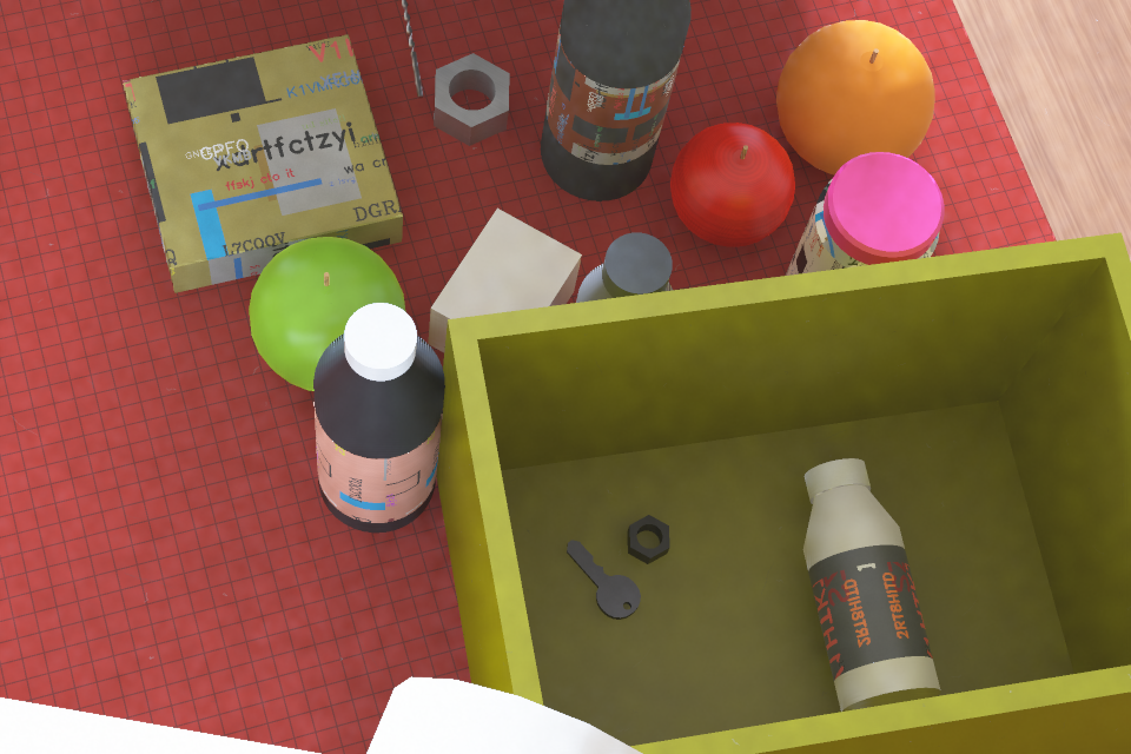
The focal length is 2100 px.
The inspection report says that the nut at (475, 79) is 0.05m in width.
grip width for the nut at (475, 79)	0.05m.
